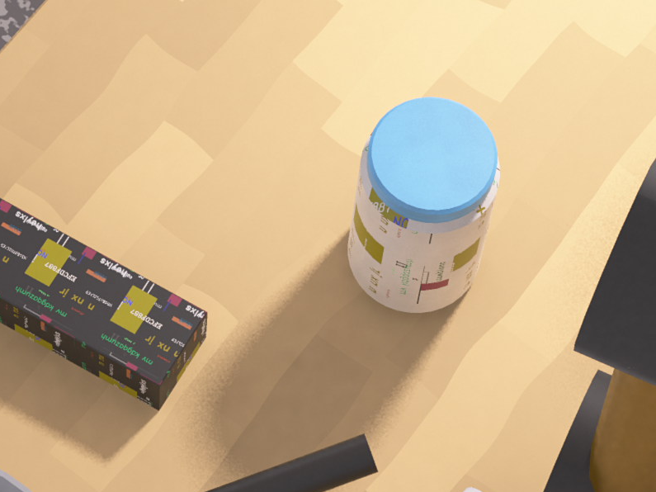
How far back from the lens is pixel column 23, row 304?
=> roughly 6.3 ft
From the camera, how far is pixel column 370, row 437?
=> roughly 6.4 ft
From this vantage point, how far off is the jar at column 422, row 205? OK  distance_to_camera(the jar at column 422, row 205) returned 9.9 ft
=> 9.9 ft
